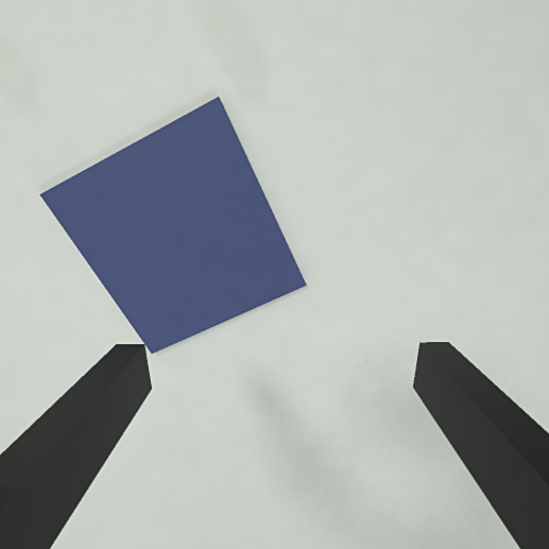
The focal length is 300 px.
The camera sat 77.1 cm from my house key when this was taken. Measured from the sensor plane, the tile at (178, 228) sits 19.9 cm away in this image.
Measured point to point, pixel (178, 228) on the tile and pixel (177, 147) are 5 cm apart.
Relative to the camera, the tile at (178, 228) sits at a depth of 19.9 cm.
